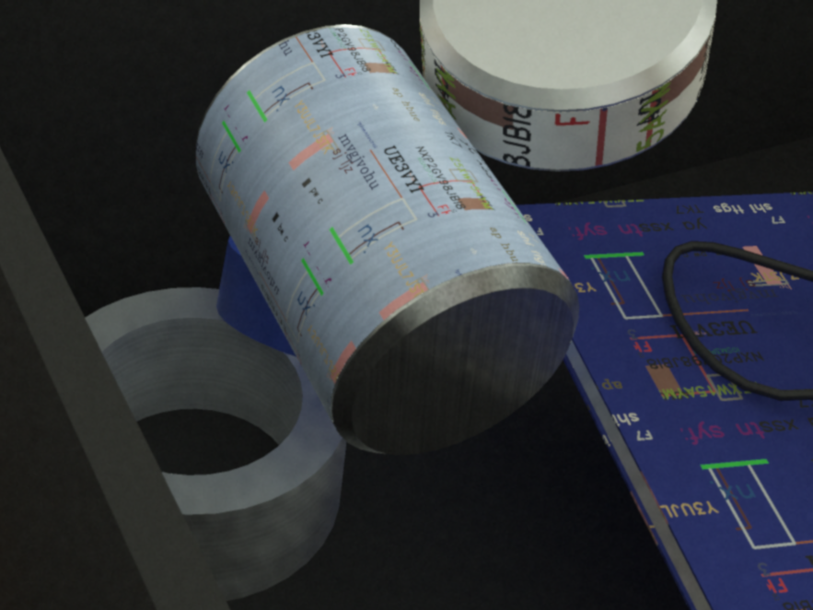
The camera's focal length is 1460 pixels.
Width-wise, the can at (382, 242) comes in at 7 cm.
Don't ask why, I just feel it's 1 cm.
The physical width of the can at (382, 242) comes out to 7 cm.
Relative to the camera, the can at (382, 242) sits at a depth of 38 cm.
